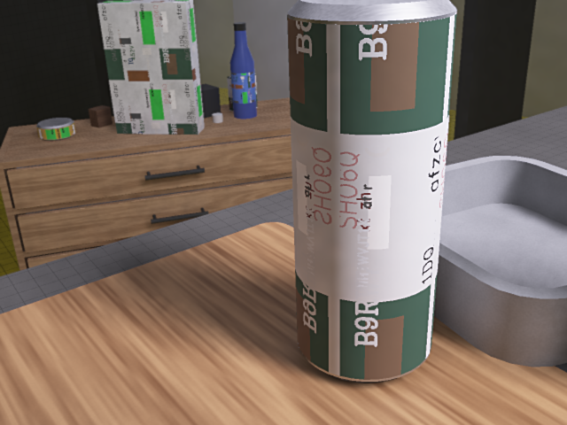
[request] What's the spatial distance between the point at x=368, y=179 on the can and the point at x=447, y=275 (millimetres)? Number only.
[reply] 82
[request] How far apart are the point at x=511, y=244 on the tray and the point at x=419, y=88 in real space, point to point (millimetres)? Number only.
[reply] 165
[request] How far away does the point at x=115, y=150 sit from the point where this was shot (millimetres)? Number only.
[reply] 1395
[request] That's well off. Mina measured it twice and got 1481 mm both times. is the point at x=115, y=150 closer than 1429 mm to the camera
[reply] nope
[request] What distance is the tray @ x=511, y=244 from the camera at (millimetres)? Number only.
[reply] 340
